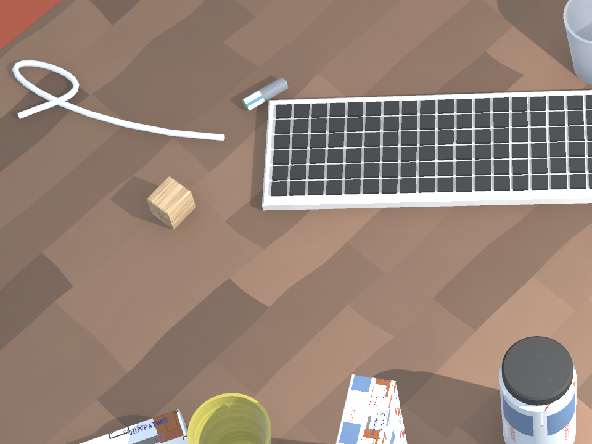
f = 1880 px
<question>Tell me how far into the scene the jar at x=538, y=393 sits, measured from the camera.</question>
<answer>roughly 1.64 metres</answer>
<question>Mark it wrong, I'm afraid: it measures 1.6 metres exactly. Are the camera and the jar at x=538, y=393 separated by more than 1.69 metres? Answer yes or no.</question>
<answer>no</answer>
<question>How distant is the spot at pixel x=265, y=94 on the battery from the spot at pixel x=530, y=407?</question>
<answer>roughly 0.5 metres</answer>
